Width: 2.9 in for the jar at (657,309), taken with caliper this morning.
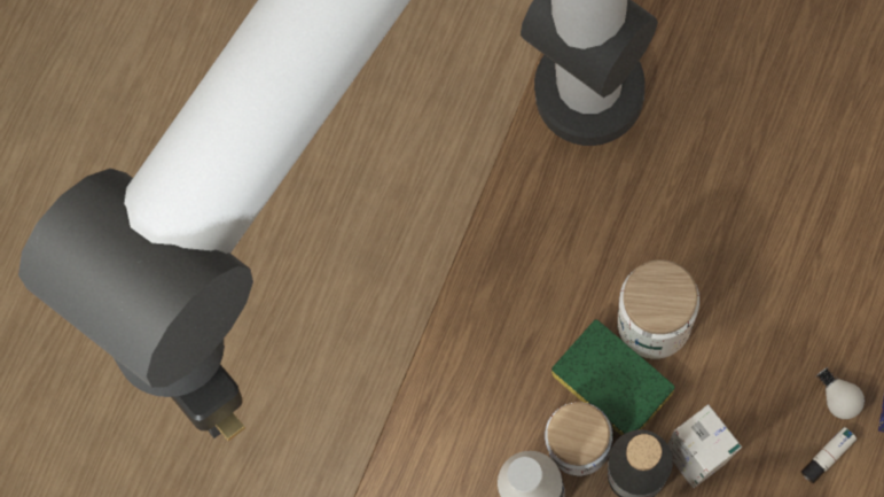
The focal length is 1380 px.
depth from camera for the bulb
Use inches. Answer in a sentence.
That's 55.6 in.

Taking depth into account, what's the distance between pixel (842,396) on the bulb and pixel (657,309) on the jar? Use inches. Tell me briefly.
9 in

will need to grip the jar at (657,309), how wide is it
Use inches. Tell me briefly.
2.9 in, as you mentioned.

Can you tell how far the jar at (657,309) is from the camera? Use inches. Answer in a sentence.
The camera is 52.1 in from the jar at (657,309).

